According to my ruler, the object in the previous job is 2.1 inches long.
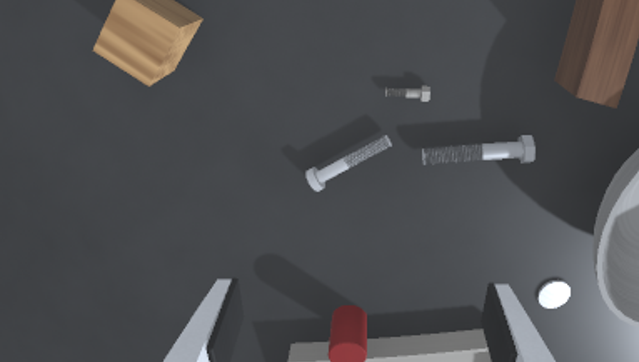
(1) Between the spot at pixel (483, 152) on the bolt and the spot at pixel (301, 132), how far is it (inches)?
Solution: 3.4 inches
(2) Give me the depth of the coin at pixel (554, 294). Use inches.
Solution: 10.2 inches
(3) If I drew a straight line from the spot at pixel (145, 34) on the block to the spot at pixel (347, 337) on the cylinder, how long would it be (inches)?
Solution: 7 inches
